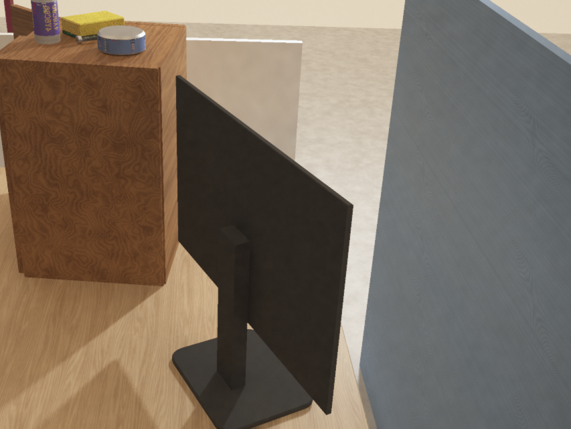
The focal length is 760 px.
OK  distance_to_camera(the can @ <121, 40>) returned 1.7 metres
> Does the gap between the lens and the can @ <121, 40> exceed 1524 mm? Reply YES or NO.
YES
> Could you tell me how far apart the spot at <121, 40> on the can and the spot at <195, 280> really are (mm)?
626 mm
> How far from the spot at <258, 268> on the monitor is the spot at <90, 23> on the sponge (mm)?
801 mm
